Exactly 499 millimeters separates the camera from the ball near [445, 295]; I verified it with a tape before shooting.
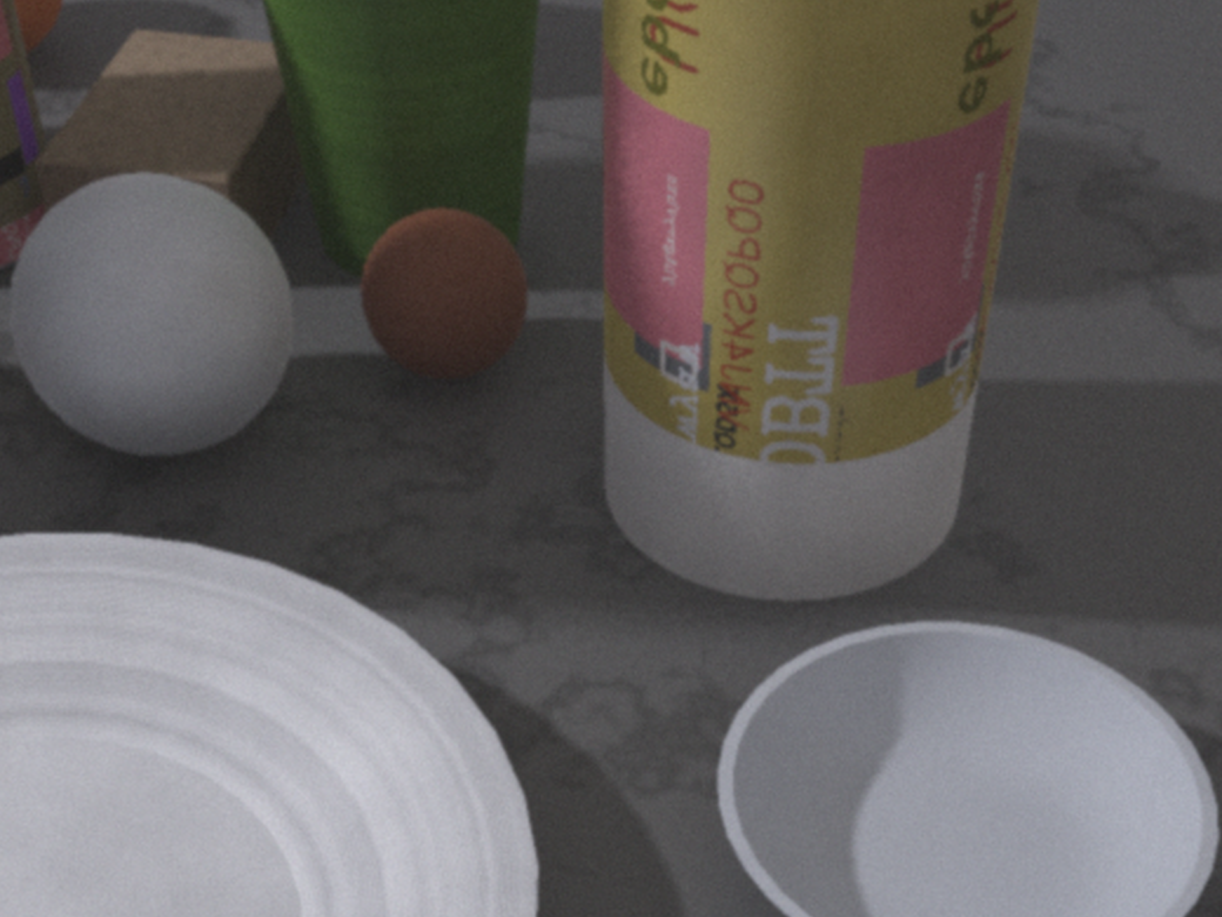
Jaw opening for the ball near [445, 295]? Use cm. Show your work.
Depth: about 49.9 cm (as stated)
Edge pixels: (363, 293), (525, 293)
Size in pixels = 525 - 363 = 162 px
Focal length: about 1990 px
Real size = depth * size in pixels / focal length = 49.9 * 162 / 1990 = 4.1 cm
